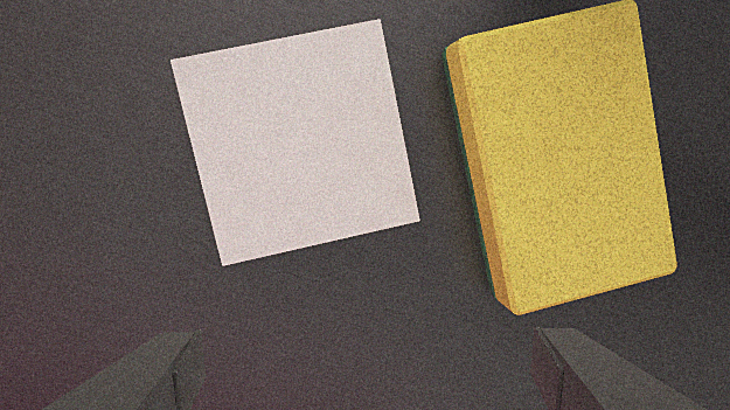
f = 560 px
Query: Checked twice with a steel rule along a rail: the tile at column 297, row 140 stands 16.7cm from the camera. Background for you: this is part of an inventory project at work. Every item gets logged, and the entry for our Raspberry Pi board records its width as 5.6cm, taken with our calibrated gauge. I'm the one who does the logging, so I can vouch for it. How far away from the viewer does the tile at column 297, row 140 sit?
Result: 16.7cm
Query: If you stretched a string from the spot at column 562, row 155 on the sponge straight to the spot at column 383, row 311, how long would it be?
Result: about 7.3cm
